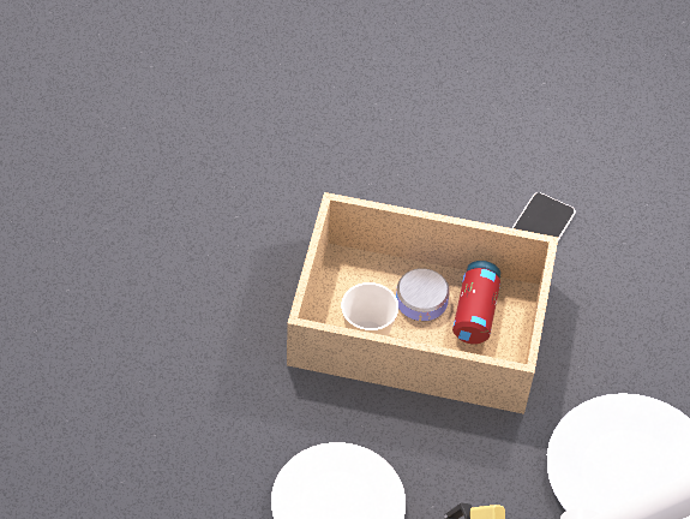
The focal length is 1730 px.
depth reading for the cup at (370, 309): 9 ft
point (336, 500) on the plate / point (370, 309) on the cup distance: 1 ft
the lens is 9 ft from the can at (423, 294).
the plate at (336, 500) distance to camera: 8 ft
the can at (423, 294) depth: 9 ft
